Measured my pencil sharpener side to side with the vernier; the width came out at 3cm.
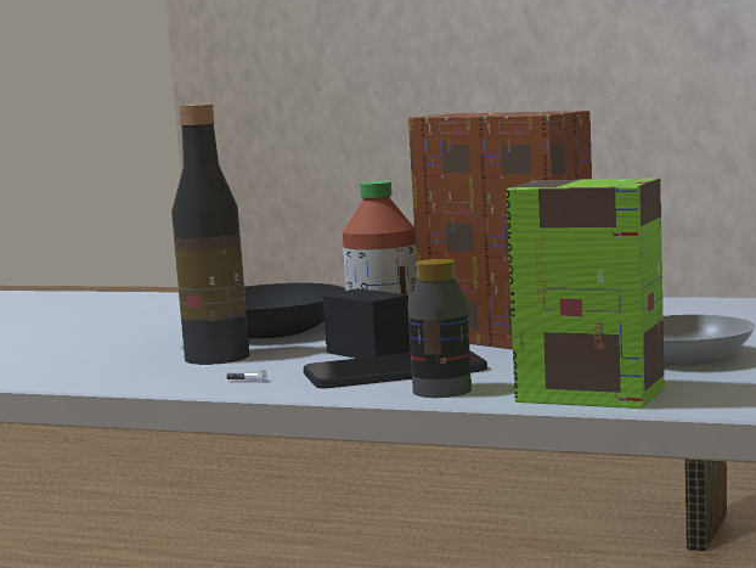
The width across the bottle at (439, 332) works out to 5cm.
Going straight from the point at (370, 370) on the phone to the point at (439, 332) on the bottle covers 11cm.
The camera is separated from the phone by 120cm.
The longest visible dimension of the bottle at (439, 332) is 11cm.
